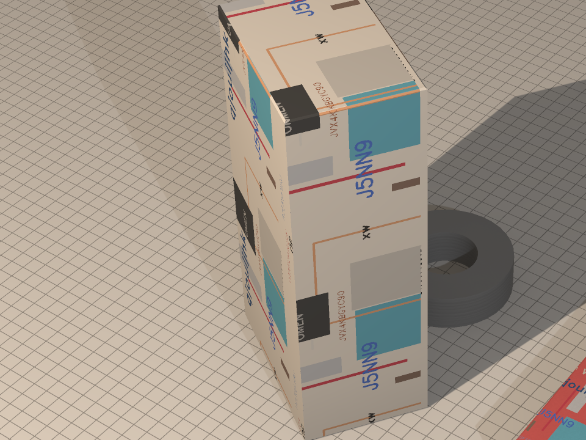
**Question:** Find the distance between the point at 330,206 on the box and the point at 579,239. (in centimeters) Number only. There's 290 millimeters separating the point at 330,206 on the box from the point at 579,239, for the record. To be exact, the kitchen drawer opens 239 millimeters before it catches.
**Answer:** 29

